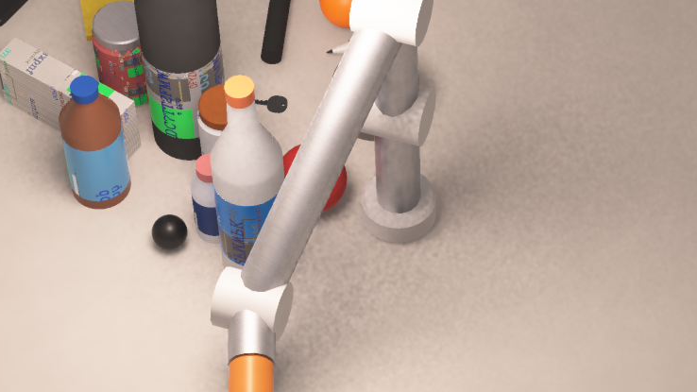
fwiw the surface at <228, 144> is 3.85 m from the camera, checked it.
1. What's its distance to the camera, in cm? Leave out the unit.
385
